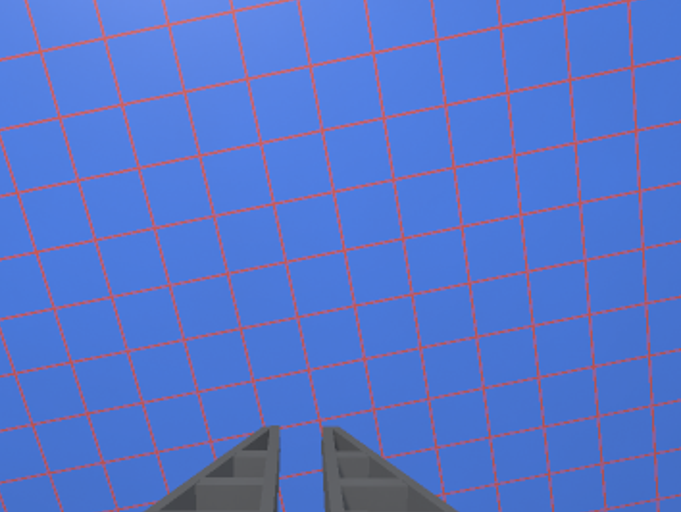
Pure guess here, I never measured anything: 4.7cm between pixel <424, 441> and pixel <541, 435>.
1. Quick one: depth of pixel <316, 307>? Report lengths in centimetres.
~15.9cm.
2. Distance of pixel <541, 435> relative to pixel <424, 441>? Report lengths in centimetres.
~3.5cm.
